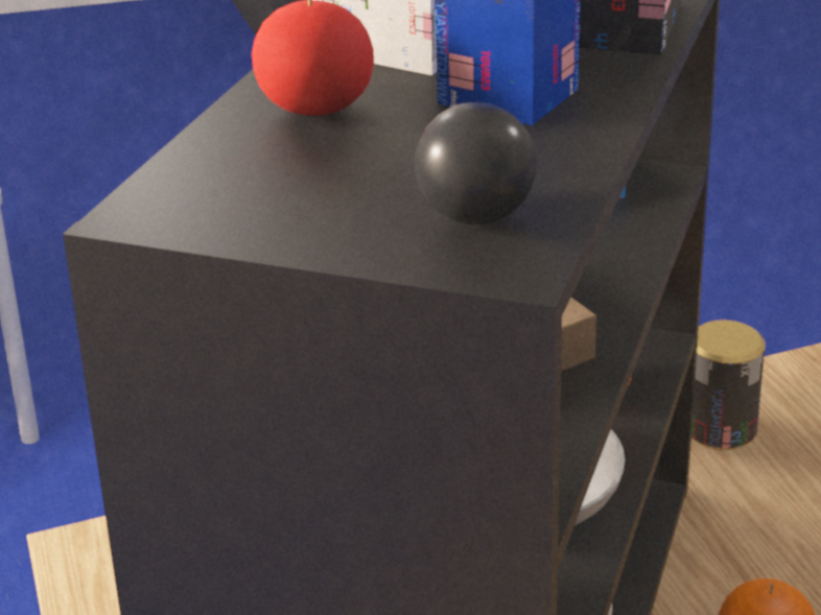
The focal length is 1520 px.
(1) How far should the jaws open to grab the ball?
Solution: ~6 cm
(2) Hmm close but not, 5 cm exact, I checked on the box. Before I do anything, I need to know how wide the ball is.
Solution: 5 cm
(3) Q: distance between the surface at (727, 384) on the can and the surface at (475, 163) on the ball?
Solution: ~57 cm
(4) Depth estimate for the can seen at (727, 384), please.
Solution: ~113 cm
